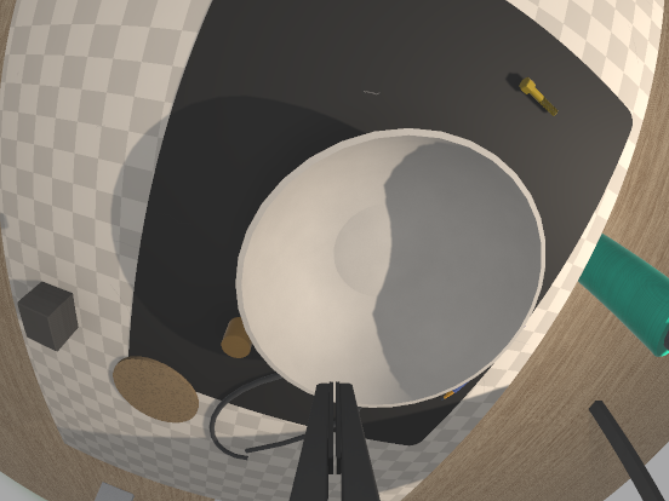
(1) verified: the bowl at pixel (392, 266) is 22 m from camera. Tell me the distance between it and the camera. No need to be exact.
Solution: About 22 cm, going by the photo. Is 22 m a typo?
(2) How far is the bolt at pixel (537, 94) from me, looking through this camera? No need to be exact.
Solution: 17 cm
